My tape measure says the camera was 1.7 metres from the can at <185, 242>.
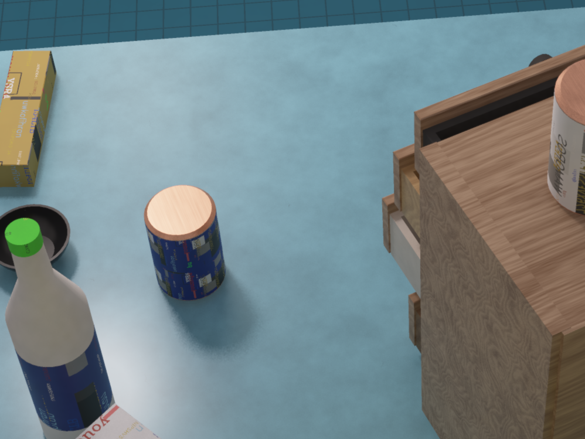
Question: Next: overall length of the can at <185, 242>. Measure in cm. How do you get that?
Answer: Distance from the camera = 170.0 cm (as stated)
Opposite edges: (175, 185), (194, 299)
Apparent span = sqrt((194 - 175)^2 + (299 - 185)^2) = 116 px
Focal length ≈ 1620 px
Real span = distance from the camera * apparent span / focal length = 170.0 * 116 / 1620 = 12.2 cm
